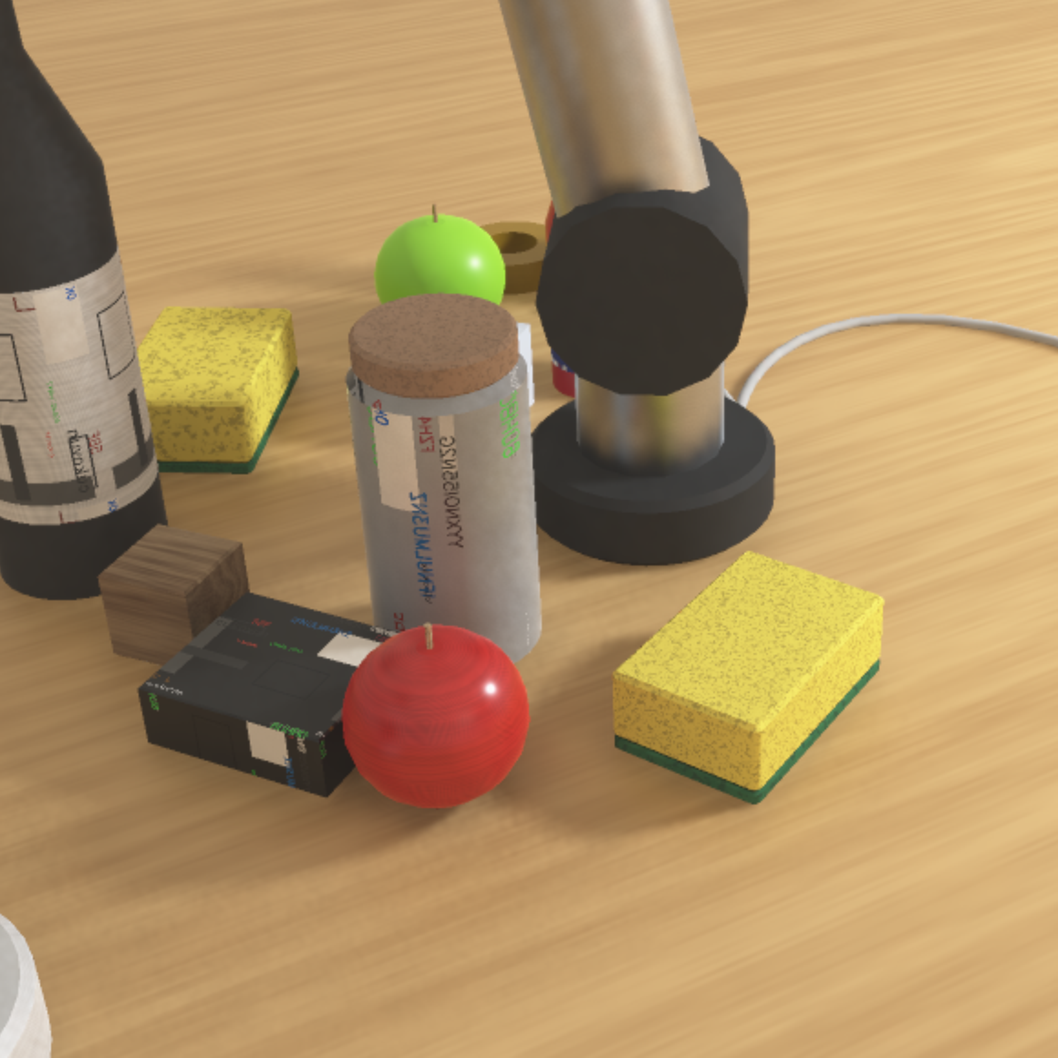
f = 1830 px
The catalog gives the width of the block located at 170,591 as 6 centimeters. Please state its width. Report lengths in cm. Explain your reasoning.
Physical size = 6.0 cm, as given
Answer: 6.0 cm
